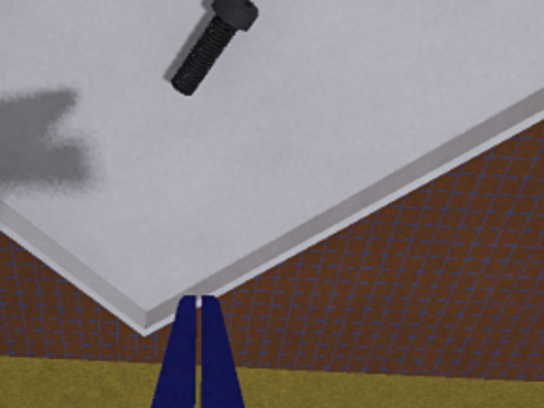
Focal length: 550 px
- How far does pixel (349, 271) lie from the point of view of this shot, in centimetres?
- 28.2 centimetres
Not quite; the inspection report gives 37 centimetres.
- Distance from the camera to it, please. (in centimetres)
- 37 centimetres
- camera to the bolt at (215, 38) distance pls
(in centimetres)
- 23.8 centimetres
